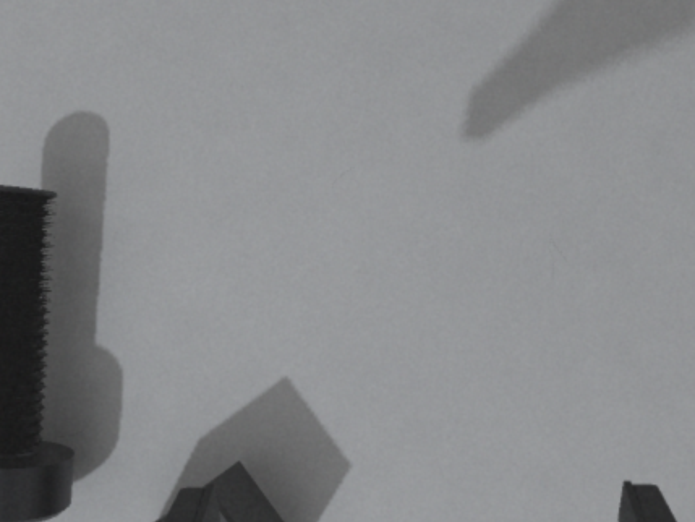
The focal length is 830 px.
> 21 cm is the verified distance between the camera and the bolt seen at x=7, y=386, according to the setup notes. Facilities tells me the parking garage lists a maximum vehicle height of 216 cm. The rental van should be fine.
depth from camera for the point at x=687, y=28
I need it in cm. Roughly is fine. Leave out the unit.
21
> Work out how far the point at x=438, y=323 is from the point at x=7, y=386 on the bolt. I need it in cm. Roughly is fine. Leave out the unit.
11
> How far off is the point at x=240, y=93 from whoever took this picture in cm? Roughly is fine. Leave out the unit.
23
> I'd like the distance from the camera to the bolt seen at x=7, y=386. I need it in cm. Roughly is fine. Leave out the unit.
21
